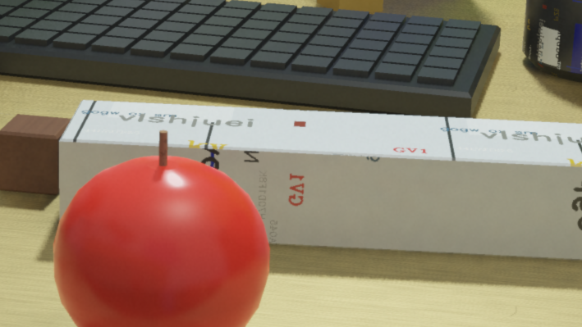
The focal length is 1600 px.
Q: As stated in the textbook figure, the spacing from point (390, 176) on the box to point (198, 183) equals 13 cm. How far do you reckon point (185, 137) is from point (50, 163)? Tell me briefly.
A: It comes to 7.3 cm.
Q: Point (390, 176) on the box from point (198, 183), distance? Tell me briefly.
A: The stated value is 13 cm.
